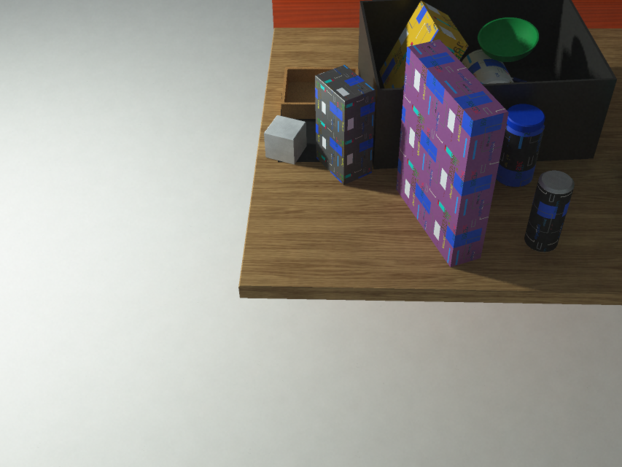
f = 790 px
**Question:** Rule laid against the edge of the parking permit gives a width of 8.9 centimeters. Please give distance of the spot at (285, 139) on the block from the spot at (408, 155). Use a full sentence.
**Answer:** A string stretched from the spot at (285, 139) on the block to the spot at (408, 155) would measure 23.8 centimeters.

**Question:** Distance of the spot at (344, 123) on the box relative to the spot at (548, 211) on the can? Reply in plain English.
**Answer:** Straight-line distance, the spot at (548, 211) on the can to the spot at (344, 123) on the box: 35.4 centimeters.

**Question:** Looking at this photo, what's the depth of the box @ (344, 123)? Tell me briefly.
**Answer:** The box @ (344, 123) is at a depth of 130.7 centimeters.

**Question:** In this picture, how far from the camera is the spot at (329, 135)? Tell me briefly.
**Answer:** The camera depth at the spot at (329, 135) is 137.4 centimeters.

